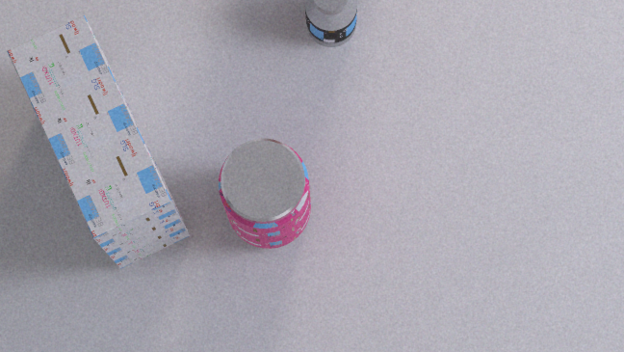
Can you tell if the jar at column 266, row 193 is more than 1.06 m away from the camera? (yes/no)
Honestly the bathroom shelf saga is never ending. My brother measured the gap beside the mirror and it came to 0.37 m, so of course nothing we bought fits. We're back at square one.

yes

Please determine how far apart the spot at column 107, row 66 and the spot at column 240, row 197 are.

0.14 m

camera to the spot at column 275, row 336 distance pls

1.67 m

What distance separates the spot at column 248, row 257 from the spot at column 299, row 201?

0.15 m

